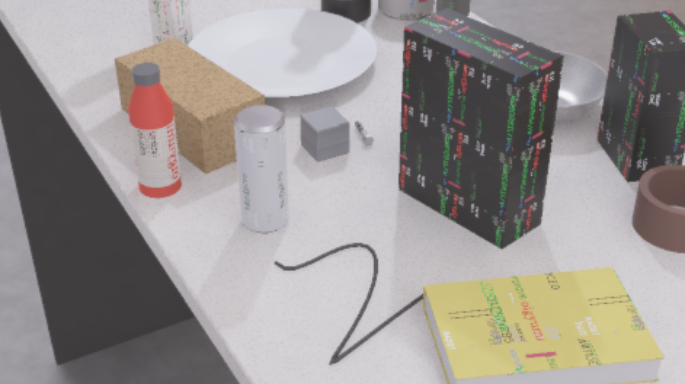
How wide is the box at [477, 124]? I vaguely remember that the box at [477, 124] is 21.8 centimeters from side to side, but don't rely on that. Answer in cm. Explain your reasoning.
Distance from the camera ≈ 108.4 cm
Edge pixels: (402, 118), (552, 139)
Size in the image = √((552 − 402)² + (139 − 118)²) = 151 px
Focal length ≈ 1040 px
Real size = distance from the camera × size in the image ÷ focal length = 108.4 × 151 ÷ 1040 = 15.7 cm
